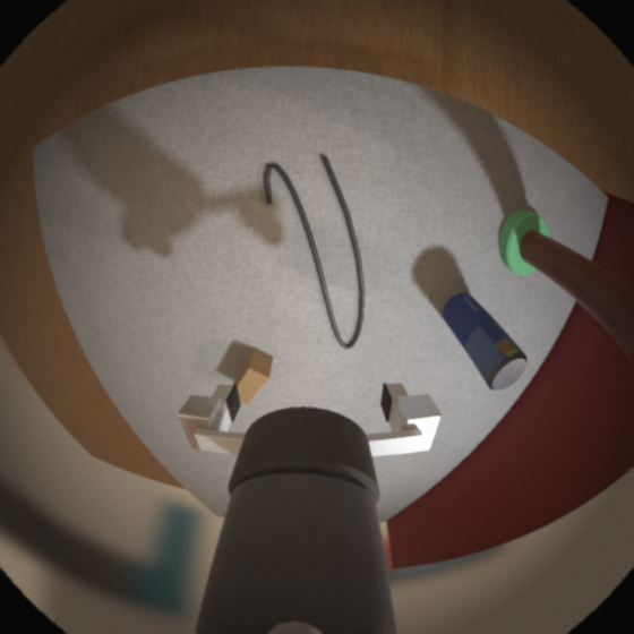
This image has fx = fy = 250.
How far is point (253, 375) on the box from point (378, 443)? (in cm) 22.5 centimetres
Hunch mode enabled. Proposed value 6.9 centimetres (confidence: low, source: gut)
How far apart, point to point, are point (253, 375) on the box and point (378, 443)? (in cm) 22.5 centimetres
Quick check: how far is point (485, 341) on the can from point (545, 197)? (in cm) 23.7 centimetres
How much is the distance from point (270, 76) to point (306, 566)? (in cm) 33 centimetres
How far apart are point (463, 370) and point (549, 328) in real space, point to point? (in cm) 21.3 centimetres
